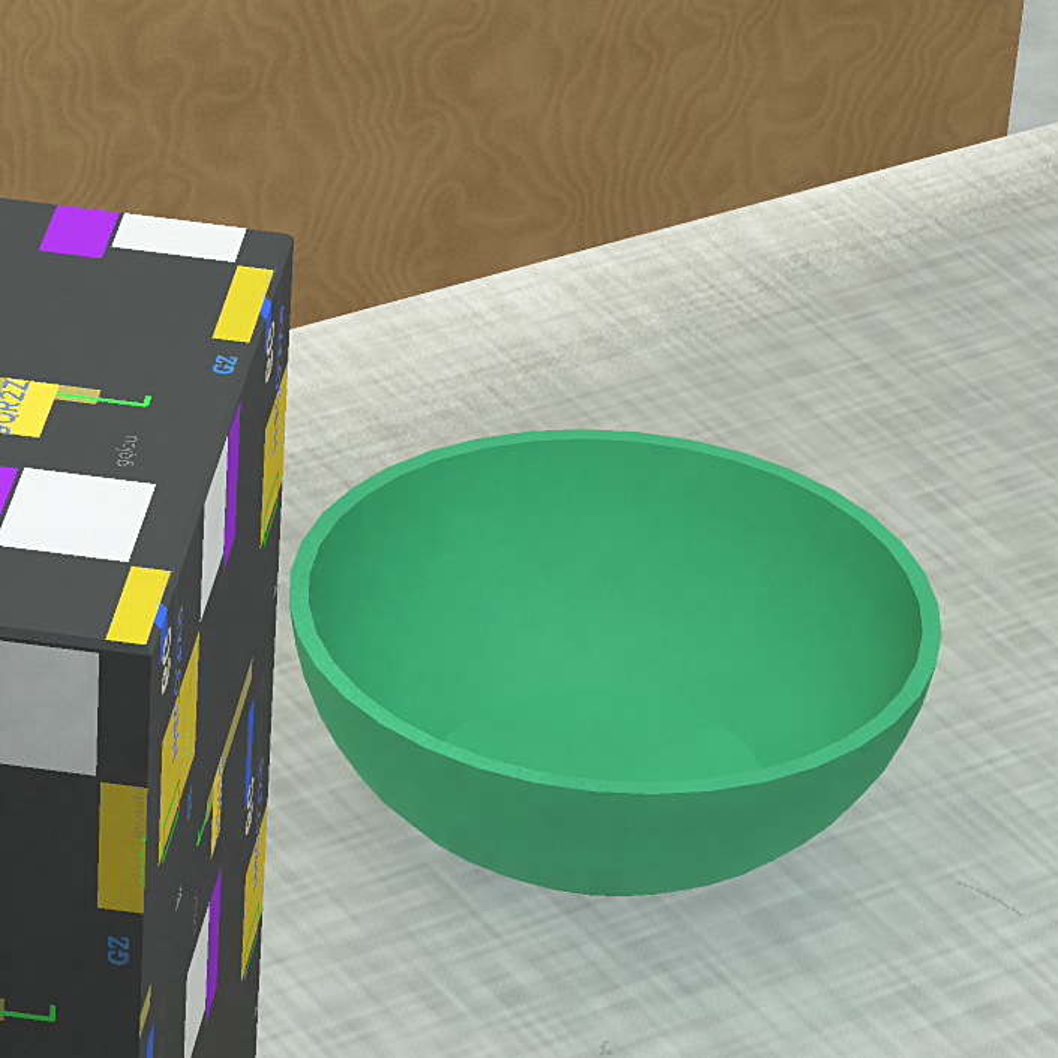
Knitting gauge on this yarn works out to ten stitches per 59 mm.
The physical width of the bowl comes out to 98 mm.
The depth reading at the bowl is 920 mm.
